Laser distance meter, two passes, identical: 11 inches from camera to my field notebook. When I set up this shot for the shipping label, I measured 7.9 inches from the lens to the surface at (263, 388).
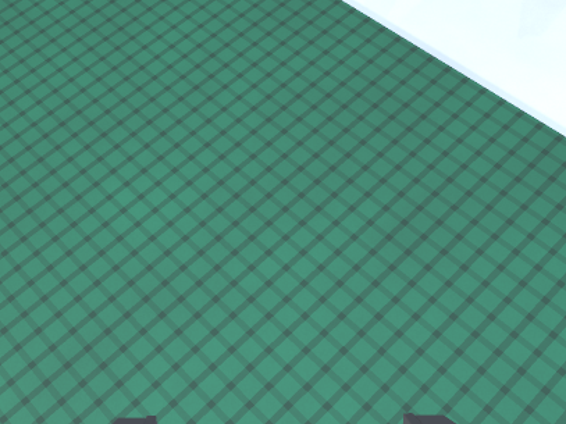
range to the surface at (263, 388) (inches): 7.9
